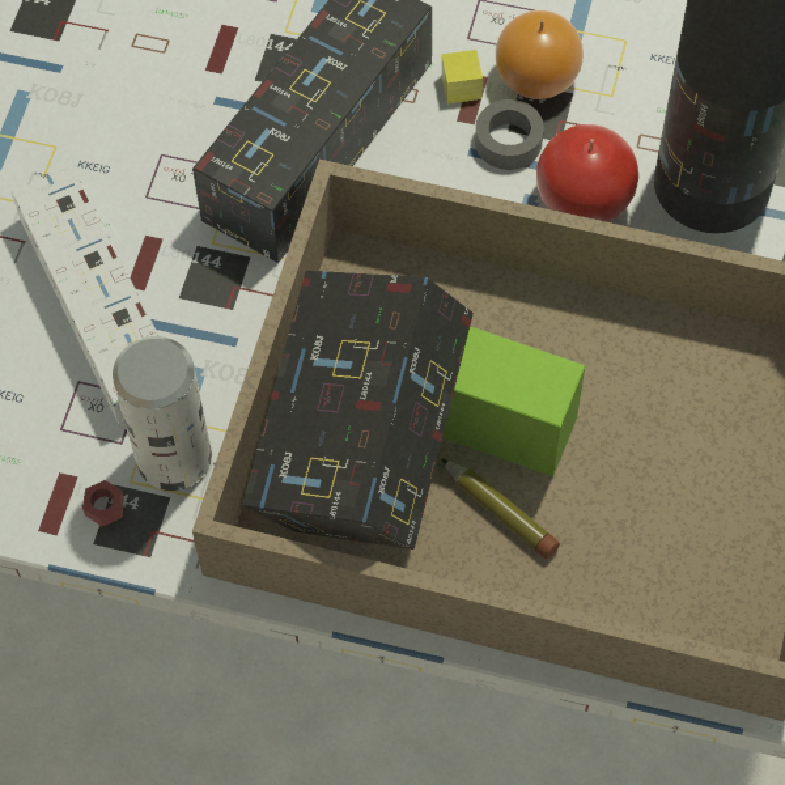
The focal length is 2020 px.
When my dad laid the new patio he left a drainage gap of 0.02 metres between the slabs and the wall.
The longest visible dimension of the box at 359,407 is 0.2 metres.
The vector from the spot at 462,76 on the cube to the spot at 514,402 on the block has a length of 0.3 metres.
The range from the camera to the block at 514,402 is 1.3 metres.
